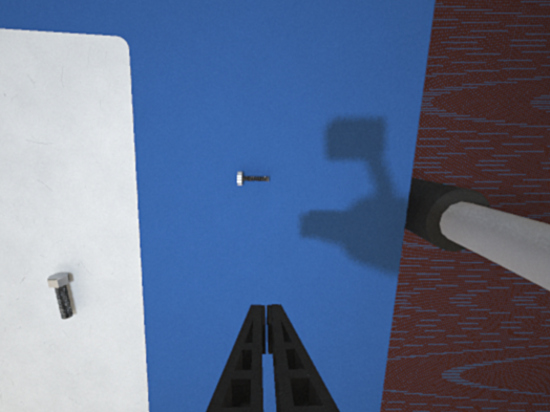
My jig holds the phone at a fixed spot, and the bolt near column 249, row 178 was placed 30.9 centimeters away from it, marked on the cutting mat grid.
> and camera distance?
30.9 centimeters
